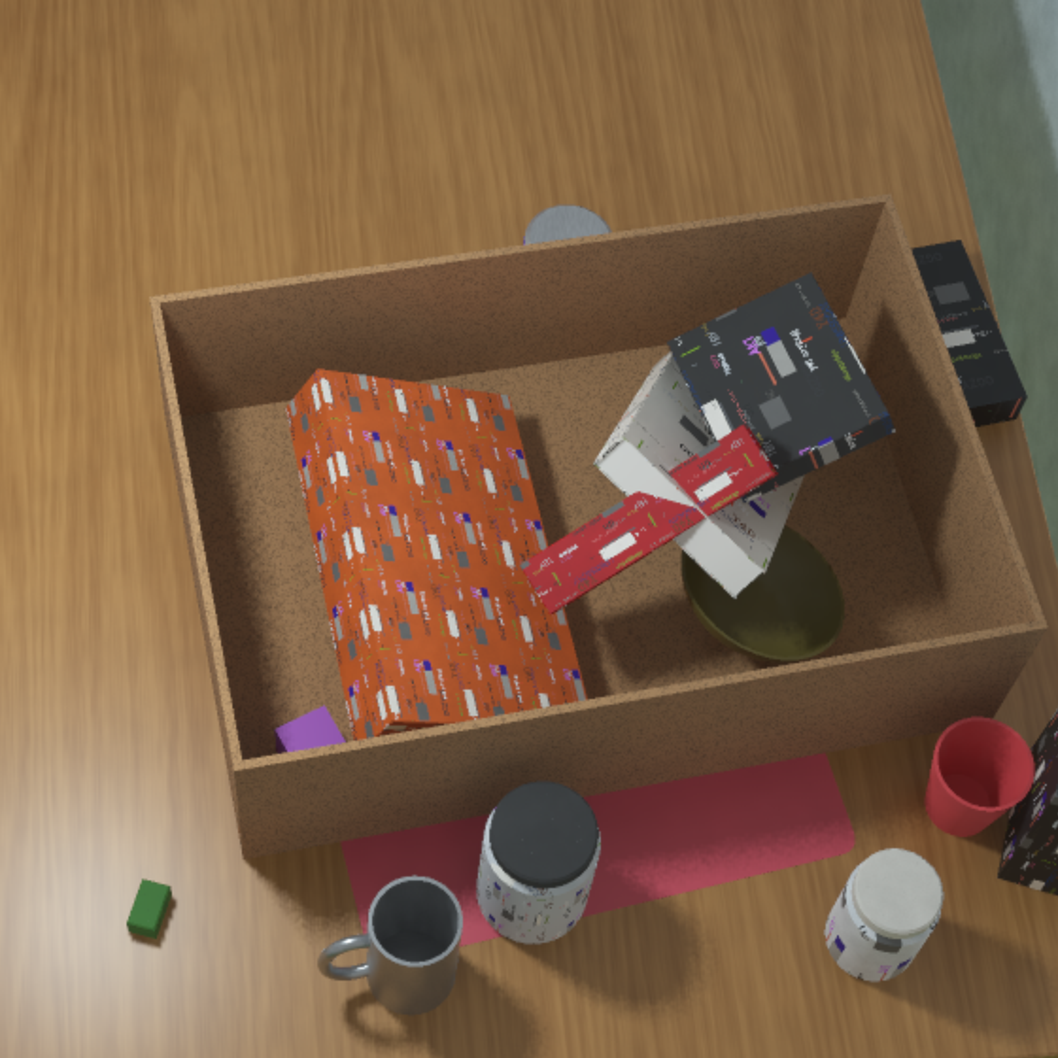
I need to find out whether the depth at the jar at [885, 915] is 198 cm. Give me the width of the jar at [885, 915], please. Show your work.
Distance from the camera ≈ 165.0 cm
Opposite edges: (844, 887), (924, 941)
Span in the image = sqrt((924 - 844)^2 + (941 - 887)^2) = 97 px
Focal length ≈ 2300 px
True span = distance from the camera * span in the image / focal length = 165.0 * 97 / 2300 = 7.0 cm
